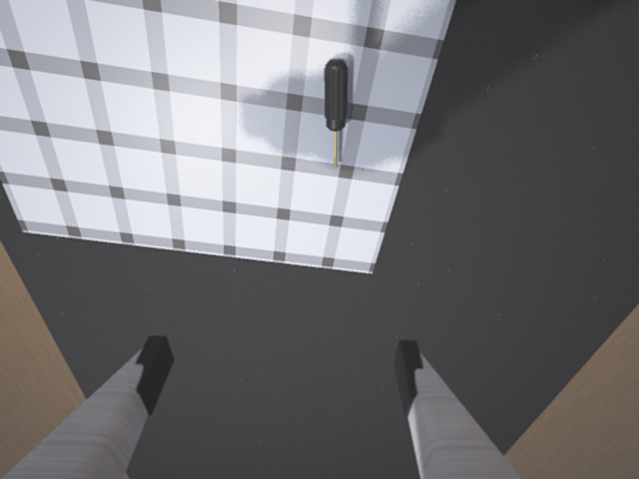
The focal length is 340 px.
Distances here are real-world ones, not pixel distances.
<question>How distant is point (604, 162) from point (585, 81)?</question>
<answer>About 0.08 m</answer>
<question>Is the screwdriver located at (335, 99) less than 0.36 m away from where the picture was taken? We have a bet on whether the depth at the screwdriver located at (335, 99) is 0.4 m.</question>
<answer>Yes</answer>
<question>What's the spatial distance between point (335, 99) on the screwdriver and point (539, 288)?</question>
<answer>About 0.32 m</answer>
